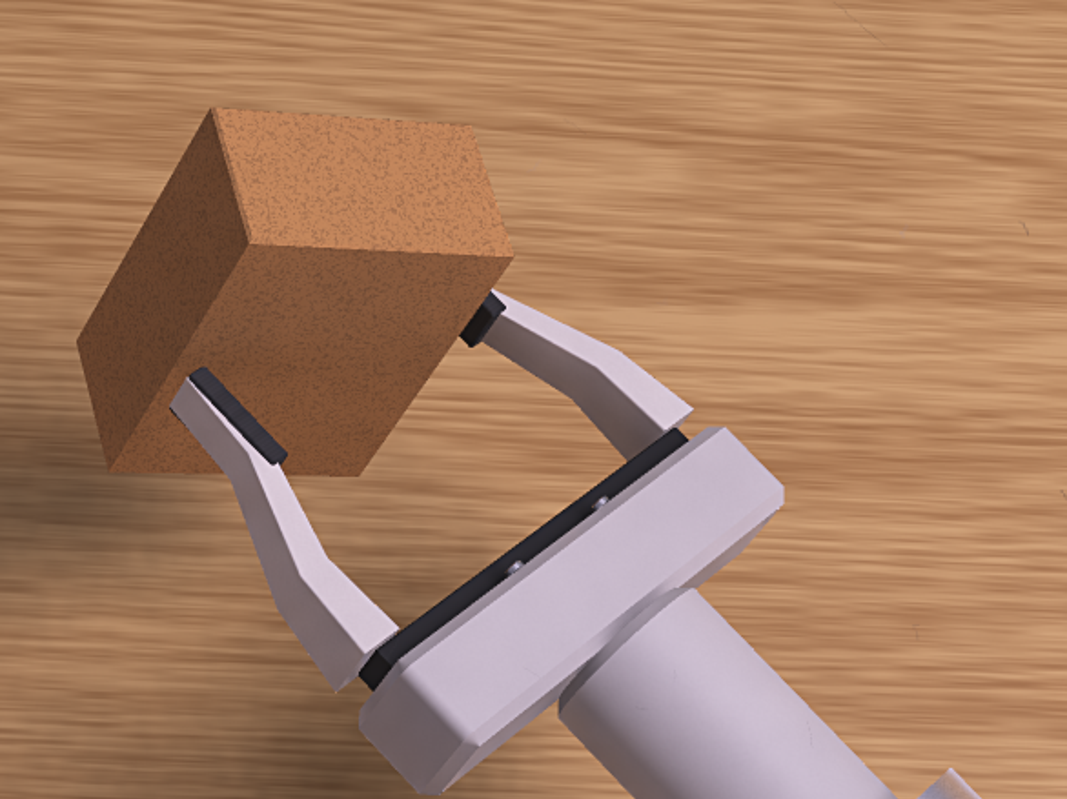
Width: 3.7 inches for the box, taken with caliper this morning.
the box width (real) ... 3.7 inches.
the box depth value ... 32.4 inches.
